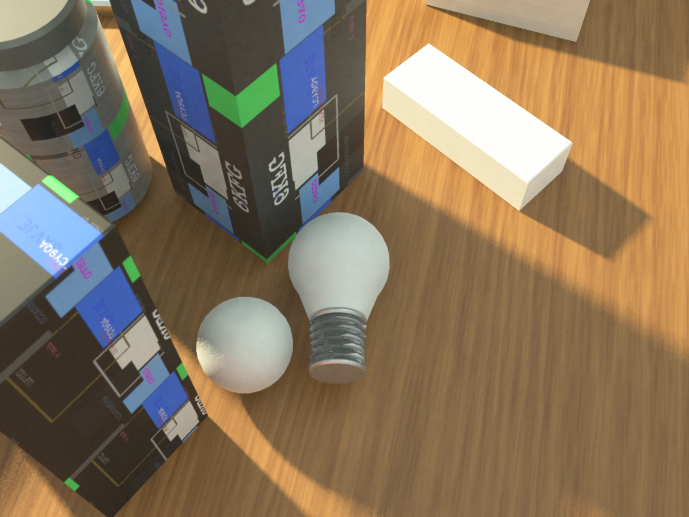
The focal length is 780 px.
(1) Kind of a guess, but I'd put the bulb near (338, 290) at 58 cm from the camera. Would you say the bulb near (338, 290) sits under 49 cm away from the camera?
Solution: yes
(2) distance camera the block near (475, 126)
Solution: roughly 40.4 cm
